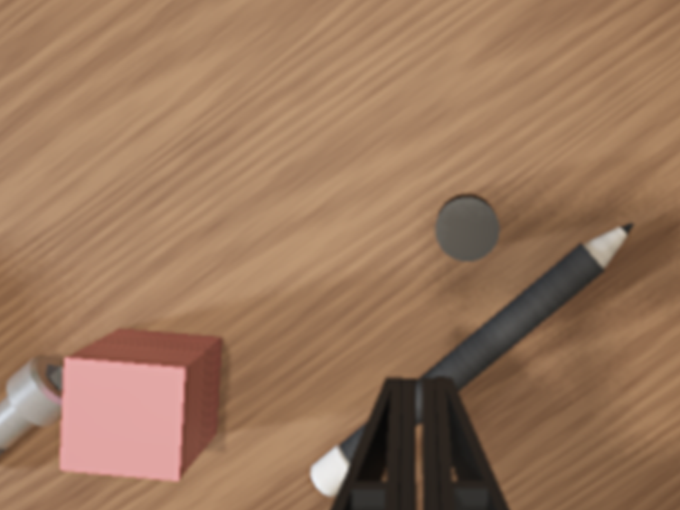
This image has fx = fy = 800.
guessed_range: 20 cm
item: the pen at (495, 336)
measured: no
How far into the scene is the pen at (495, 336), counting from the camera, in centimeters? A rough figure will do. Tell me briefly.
About 22 cm.
